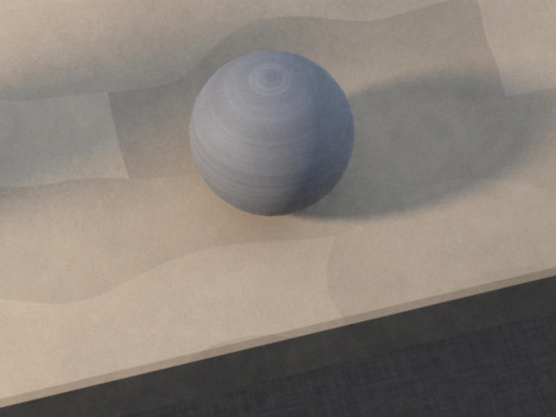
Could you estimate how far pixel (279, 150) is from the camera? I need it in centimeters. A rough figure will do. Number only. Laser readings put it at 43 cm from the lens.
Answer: 43
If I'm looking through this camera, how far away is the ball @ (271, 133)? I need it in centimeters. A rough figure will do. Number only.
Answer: 43
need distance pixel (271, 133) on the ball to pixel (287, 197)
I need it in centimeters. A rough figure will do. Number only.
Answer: 3
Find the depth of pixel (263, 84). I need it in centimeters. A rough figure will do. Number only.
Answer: 43
